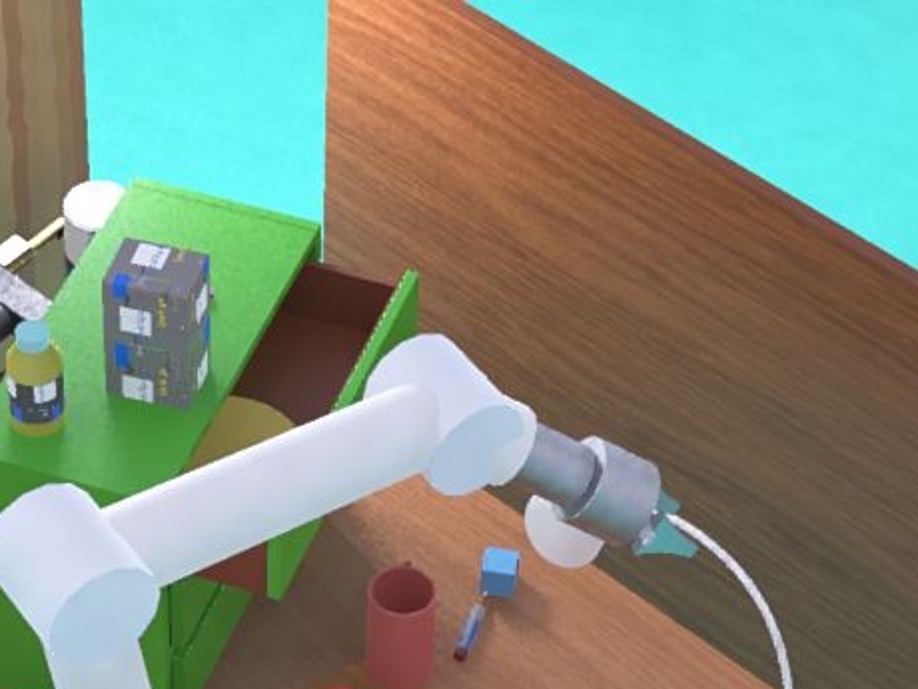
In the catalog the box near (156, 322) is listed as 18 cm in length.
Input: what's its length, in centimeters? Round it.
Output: 18
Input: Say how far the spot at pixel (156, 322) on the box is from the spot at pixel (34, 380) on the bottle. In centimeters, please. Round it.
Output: 15
